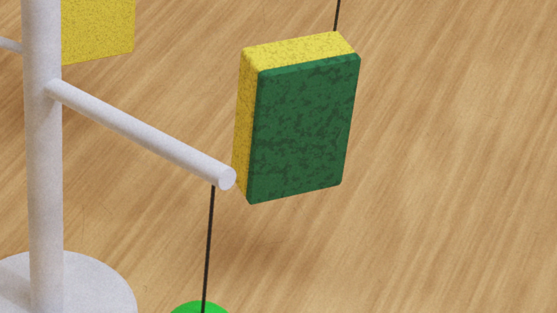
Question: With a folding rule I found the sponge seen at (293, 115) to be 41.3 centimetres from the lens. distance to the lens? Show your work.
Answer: Distance from the camera ~ 41.3 cm (given)
There's nothing to calculate: the depth is 41.3 cm.
